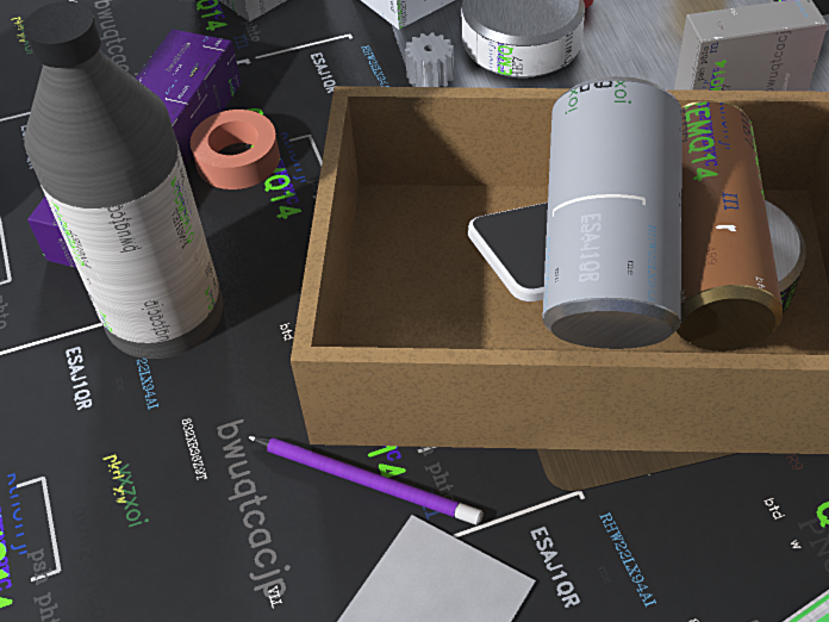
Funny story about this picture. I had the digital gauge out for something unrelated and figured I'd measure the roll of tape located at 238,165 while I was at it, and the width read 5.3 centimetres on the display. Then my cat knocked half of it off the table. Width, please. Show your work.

Physical size: about 5.3 cm (given)
No estimate is needed, so the answer is 5.3 cm.
